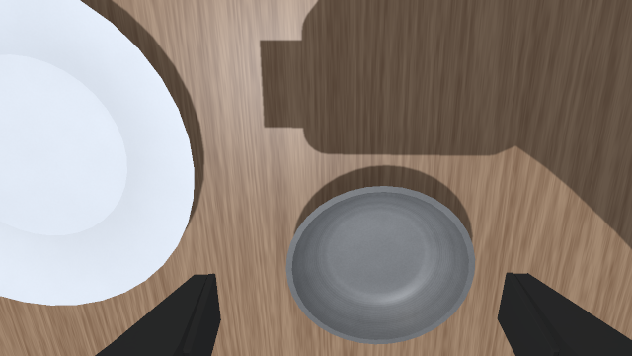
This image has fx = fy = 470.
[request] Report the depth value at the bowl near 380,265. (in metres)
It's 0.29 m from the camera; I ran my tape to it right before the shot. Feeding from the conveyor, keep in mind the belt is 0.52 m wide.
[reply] 0.29 m
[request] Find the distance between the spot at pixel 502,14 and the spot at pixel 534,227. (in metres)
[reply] 0.126 m
